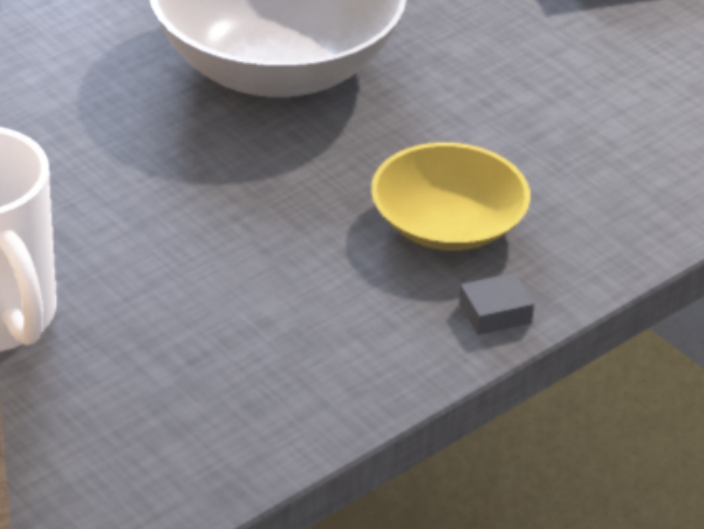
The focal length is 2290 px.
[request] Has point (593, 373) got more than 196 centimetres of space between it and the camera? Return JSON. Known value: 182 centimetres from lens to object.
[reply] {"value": false}
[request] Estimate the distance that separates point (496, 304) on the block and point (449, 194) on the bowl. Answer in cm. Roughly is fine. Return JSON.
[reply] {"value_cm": 8}
